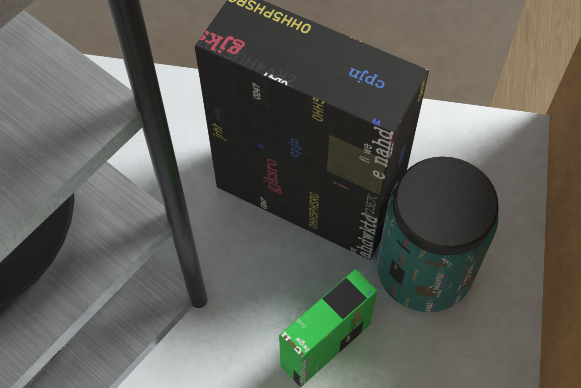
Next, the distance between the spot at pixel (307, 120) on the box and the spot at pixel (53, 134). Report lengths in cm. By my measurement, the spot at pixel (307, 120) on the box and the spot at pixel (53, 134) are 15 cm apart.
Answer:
15 cm
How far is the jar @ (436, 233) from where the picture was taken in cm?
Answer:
49.4 cm
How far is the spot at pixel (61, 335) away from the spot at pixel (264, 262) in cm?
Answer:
17.2 cm
